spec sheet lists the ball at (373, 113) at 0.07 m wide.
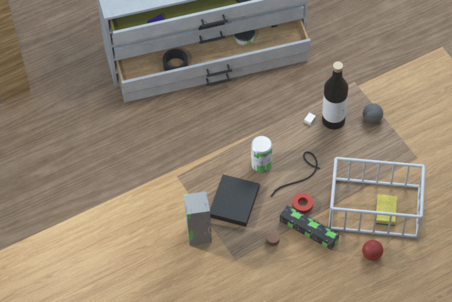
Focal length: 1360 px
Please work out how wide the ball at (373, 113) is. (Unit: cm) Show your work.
Real span = 7.0 cm, as given
No estimate is needed, so the answer is 7.0 cm.
